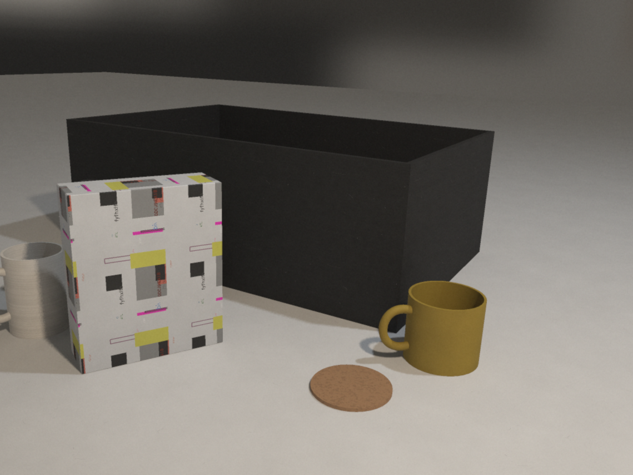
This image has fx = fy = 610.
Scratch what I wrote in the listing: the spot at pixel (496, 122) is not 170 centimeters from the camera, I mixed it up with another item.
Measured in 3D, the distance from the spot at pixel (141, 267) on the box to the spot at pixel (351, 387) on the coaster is 26 centimeters.
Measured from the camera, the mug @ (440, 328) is 67 centimeters away.
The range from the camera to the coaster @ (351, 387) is 64 centimeters.
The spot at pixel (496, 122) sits 323 centimeters from the camera.
